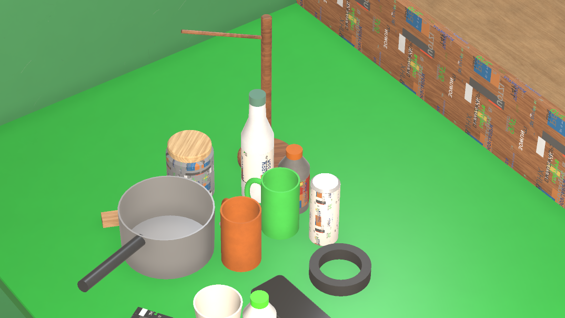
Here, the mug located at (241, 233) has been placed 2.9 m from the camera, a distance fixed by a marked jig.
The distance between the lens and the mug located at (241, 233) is 2.9 m.
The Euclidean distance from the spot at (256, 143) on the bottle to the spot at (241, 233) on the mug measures 0.2 m.
